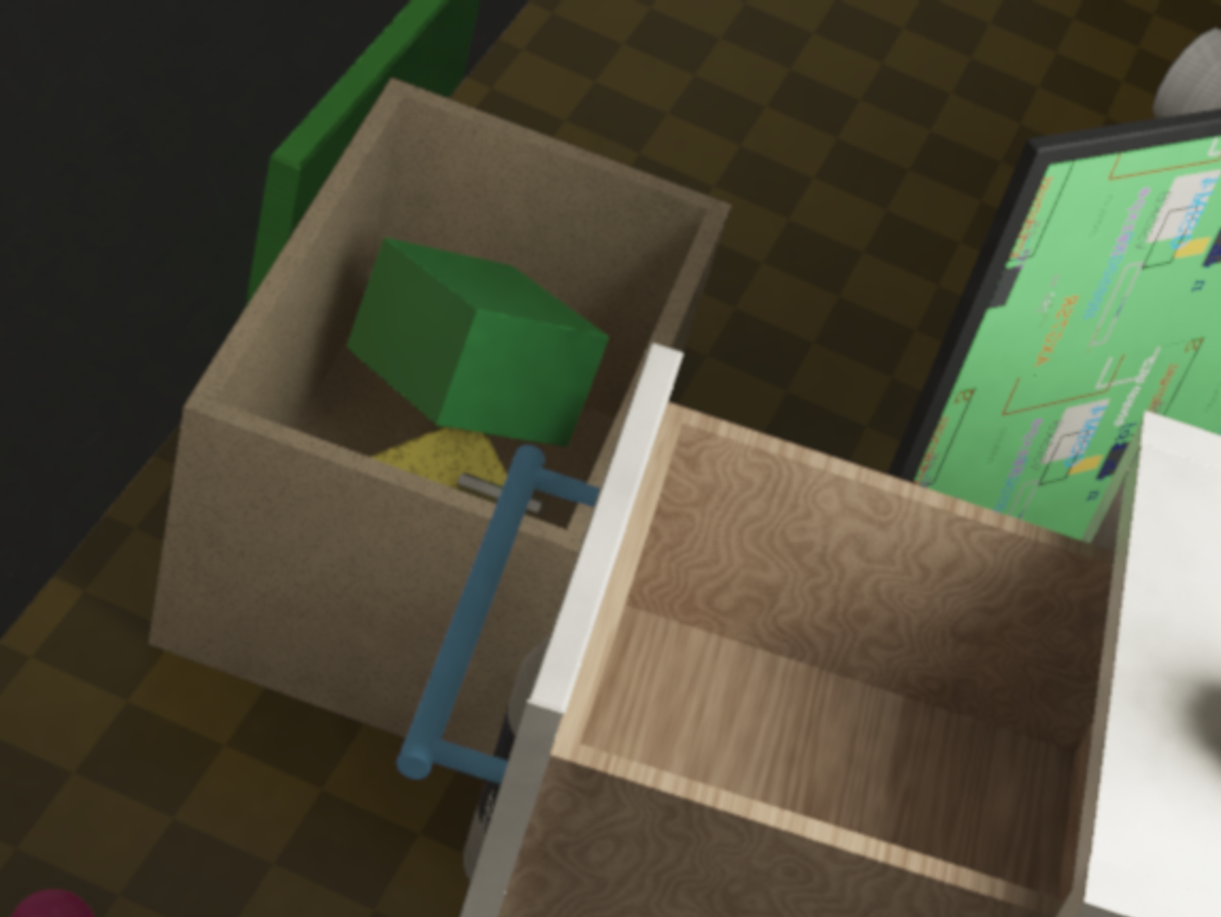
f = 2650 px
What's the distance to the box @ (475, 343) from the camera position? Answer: Approx. 1.35 meters.
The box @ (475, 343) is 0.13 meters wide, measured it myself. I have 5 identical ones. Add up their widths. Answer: 0.65 meters.
